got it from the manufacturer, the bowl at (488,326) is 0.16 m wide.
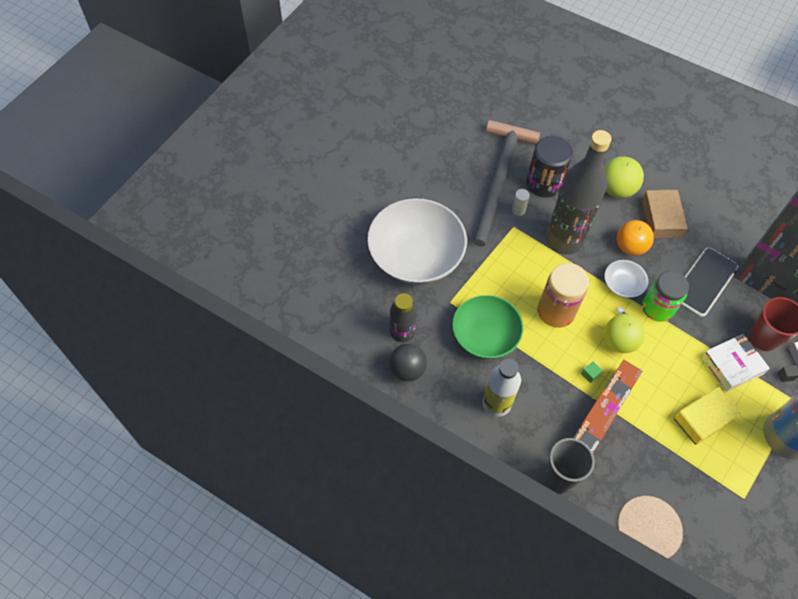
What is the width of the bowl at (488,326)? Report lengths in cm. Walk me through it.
Real size = 16.0 cm (from the question)
So the width is 16.0 cm.
